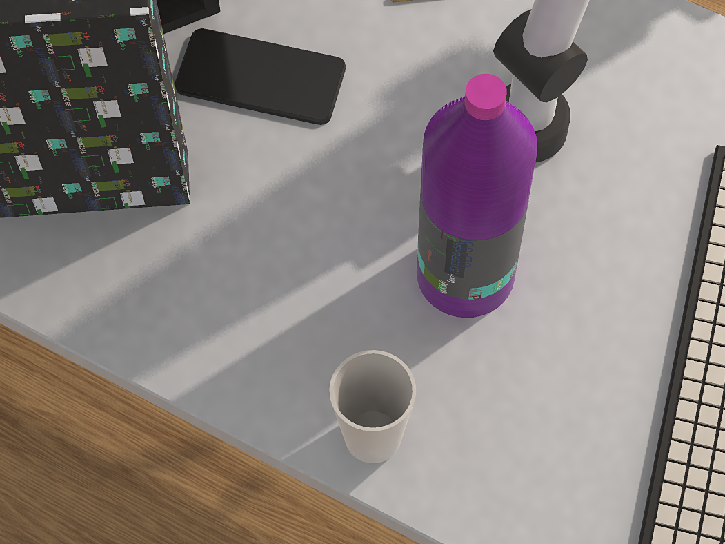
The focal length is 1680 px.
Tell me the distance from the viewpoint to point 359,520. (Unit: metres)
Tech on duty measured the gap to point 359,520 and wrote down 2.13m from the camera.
2.13
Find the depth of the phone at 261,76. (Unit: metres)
1.64
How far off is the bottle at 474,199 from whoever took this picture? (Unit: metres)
1.33
